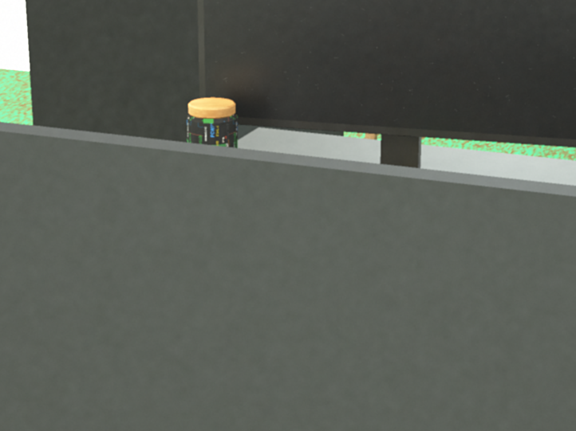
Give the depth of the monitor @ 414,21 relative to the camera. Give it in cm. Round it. 175
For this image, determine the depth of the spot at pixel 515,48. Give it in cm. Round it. 173
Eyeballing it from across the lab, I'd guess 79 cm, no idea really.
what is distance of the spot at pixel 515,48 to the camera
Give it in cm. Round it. 173
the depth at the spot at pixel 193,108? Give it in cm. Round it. 177
